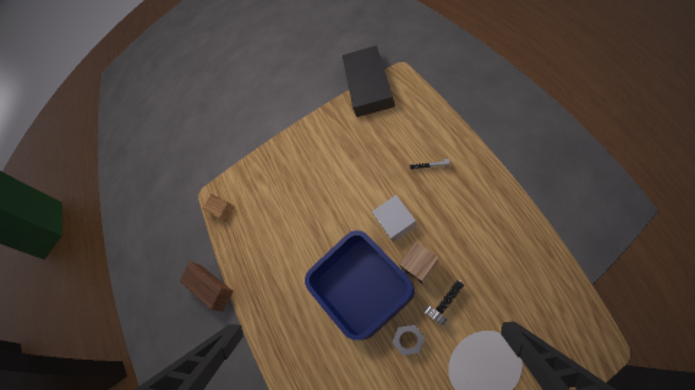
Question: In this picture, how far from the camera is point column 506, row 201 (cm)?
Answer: 38 cm

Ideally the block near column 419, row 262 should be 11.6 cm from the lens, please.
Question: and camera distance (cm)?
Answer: 35.1 cm

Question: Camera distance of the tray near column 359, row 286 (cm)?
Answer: 38.8 cm

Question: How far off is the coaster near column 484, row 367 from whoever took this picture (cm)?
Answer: 30.9 cm

